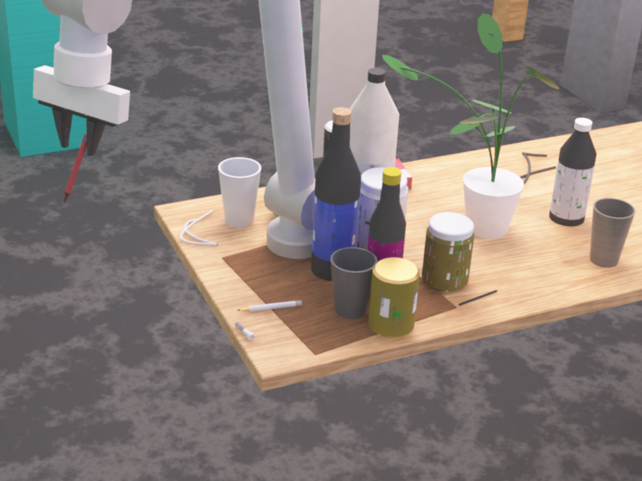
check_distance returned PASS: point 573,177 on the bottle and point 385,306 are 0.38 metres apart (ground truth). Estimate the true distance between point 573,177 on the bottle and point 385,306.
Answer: 0.38 metres
